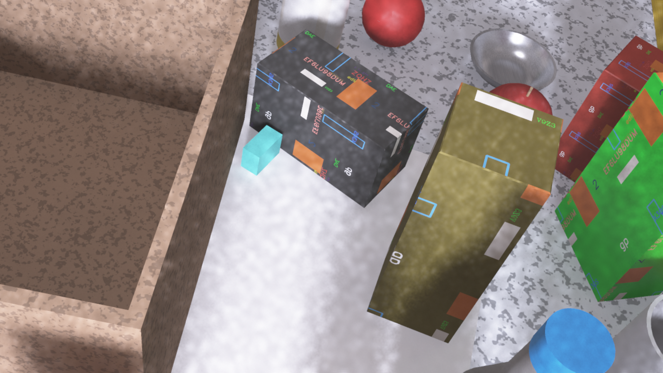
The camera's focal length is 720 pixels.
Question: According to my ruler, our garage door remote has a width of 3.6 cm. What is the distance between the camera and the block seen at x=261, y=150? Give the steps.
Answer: Physical size ≈ 2.6 cm
Opposite edges: (251, 139), (271, 160)
Size in the image = √((271 - 251)² + (160 - 139)²) = 29 px
Depth = focal length · physical size / size in the image = 720 · 2.6 / 29 = 64.6 cm
